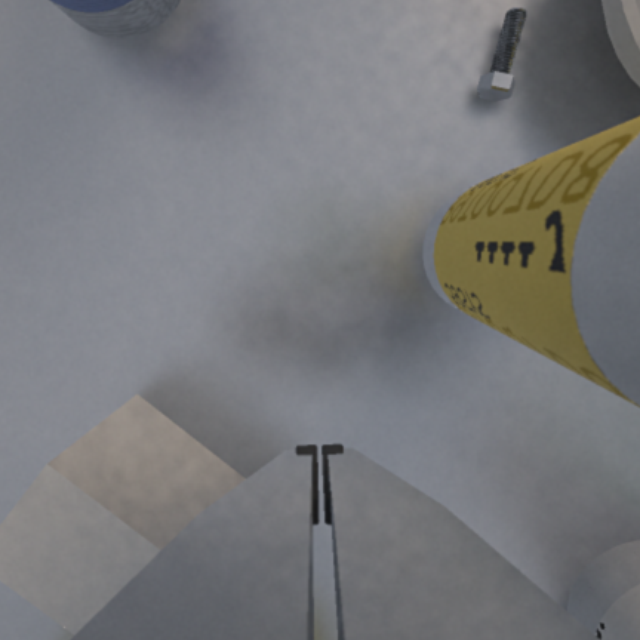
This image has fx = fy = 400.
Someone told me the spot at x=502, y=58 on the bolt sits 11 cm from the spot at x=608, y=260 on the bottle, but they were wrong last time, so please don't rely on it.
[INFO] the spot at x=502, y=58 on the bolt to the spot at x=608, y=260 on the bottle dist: 10 cm
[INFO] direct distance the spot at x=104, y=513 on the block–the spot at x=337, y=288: 9 cm
